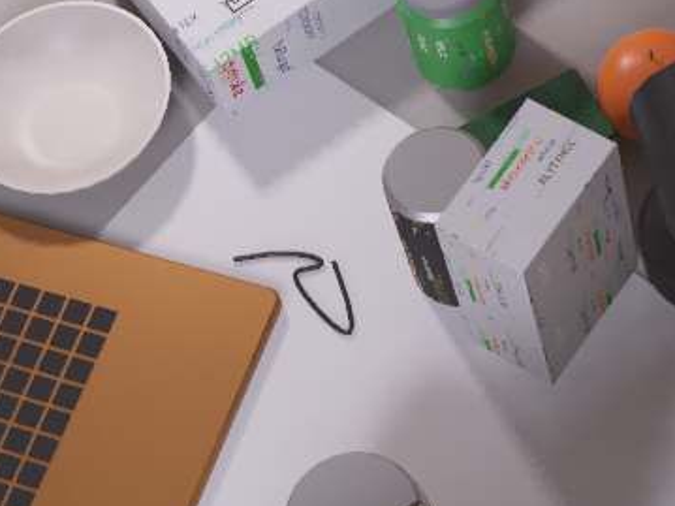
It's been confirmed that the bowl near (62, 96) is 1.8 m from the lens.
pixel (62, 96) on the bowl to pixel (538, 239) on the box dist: 0.44 m
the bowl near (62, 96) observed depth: 1.8 m
